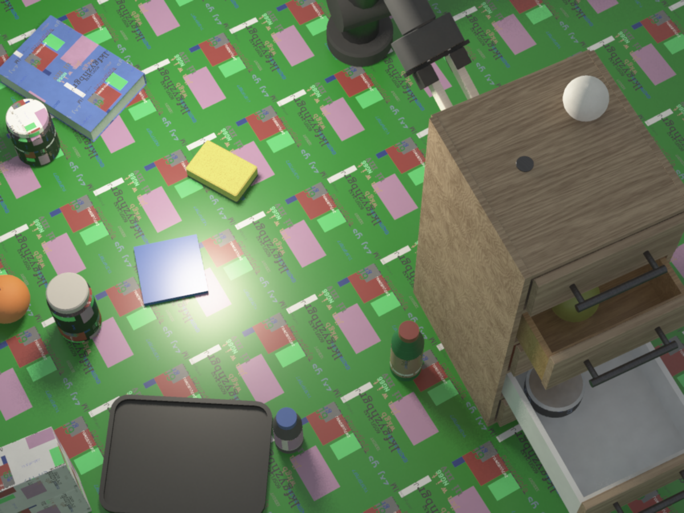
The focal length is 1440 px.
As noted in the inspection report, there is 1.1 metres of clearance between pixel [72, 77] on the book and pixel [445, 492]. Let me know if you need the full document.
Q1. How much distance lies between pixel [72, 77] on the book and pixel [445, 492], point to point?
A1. 1.1 metres

